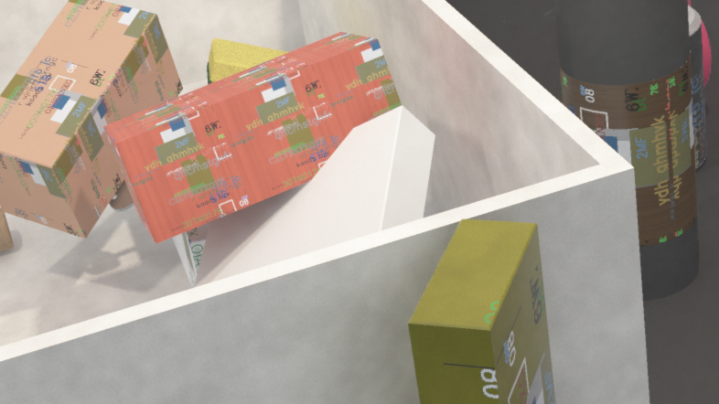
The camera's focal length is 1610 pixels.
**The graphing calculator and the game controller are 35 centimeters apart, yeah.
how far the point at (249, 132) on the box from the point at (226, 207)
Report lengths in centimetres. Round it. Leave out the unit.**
4

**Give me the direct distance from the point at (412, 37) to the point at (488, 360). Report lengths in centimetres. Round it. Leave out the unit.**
40

